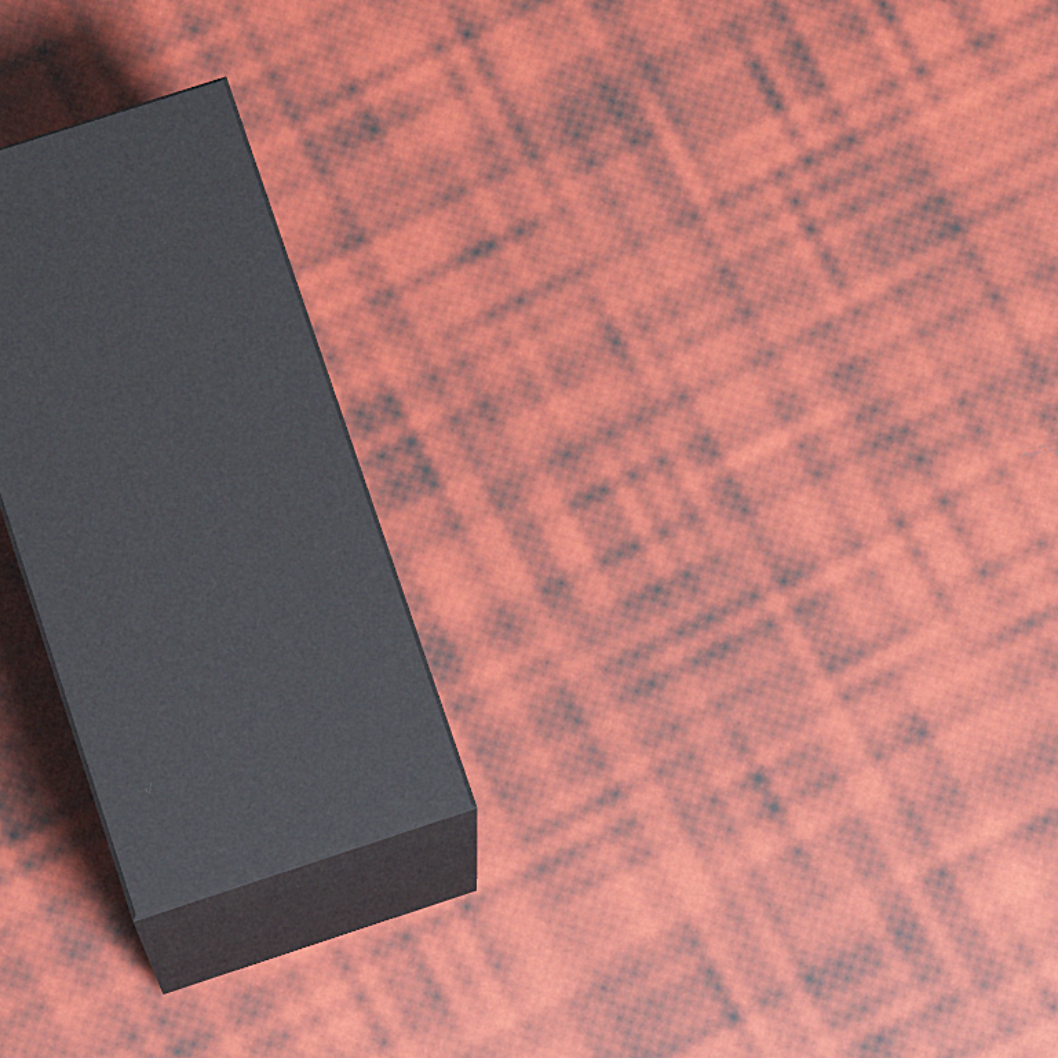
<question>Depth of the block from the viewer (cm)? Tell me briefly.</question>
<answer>Looks like 52.5 cm.</answer>
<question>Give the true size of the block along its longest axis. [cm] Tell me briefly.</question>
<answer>10.6 cm, roughly.</answer>
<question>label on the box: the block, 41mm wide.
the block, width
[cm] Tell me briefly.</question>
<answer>4.1 cm wide.</answer>
